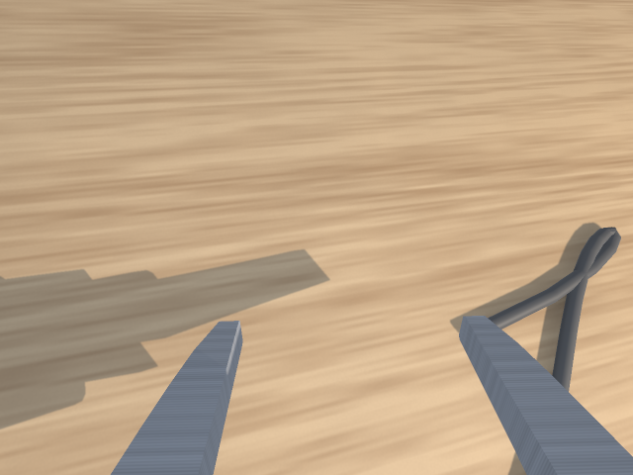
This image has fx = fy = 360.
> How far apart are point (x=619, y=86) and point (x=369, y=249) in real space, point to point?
~19.9 centimetres
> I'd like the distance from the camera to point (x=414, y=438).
~11.9 centimetres
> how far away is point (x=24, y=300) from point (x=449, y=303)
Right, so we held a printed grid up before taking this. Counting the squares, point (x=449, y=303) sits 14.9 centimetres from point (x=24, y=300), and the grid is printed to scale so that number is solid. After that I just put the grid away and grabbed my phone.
14.9 centimetres
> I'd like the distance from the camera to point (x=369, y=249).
~14.4 centimetres
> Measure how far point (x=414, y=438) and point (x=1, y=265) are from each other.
~14.9 centimetres
